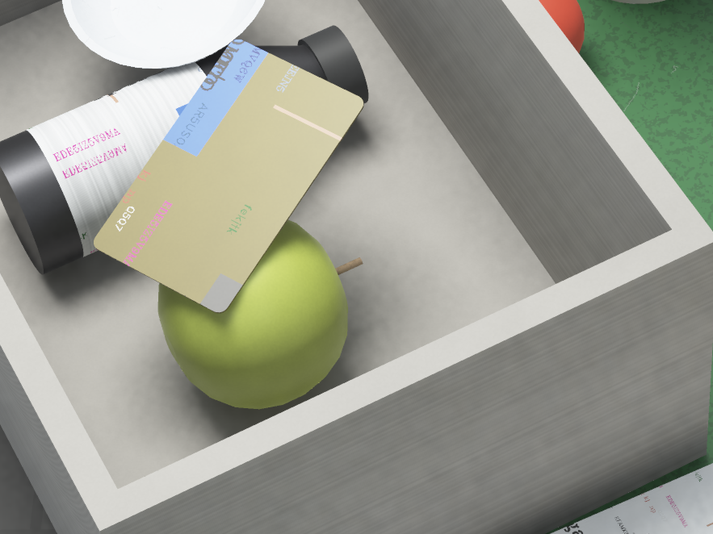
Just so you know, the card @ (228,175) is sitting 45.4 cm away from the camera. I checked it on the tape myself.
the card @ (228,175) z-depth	45.4 cm.
